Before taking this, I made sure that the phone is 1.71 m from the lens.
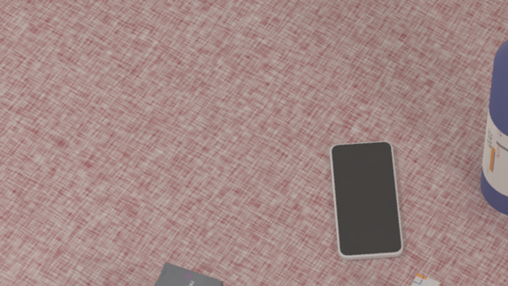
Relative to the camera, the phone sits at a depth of 1.71 m.
